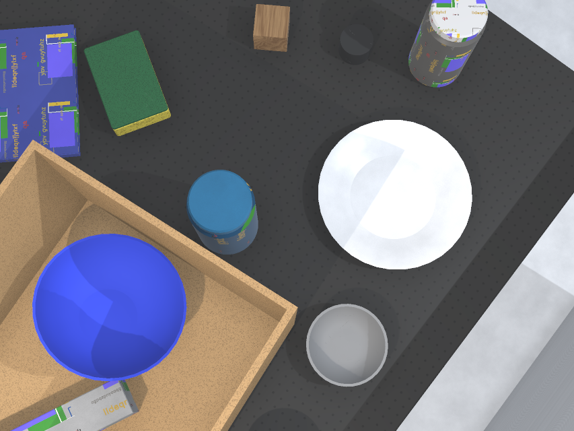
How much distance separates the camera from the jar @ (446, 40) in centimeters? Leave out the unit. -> 89
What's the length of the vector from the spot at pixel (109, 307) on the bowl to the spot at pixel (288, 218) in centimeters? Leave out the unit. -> 23.7
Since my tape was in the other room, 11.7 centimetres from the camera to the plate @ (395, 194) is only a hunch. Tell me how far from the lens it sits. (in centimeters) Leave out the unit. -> 98.7
